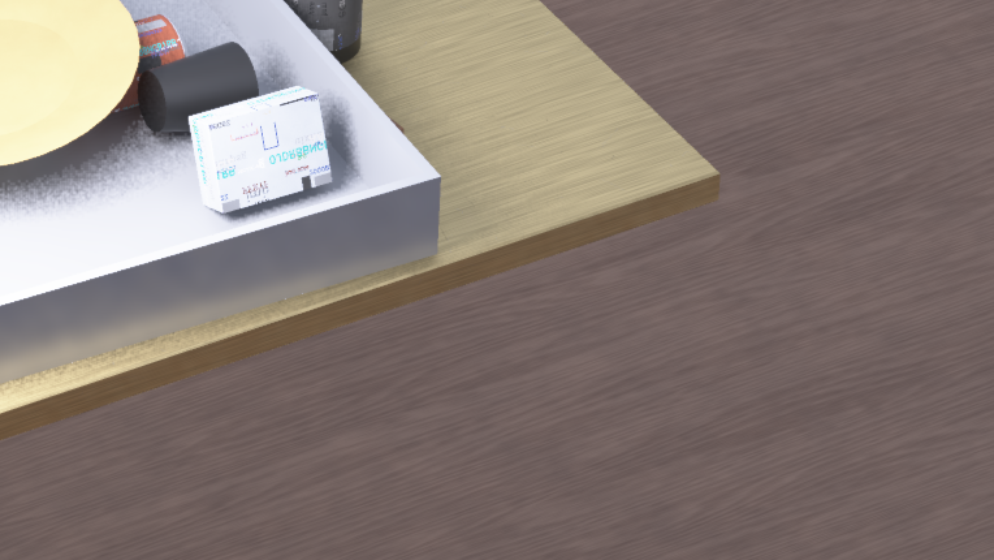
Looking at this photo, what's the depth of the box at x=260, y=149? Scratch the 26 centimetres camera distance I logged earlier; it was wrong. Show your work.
Physical size ≈ 10.6 cm
Edge pixels: (197, 167), (323, 131)
Apparent size = √((323 - 197)² + (167 - 131)²) = 131 px
Focal length ≈ 6710 px
Distance = focal length × physical size / apparent size = 6710 × 10.6 / 131 = 542.9 cm
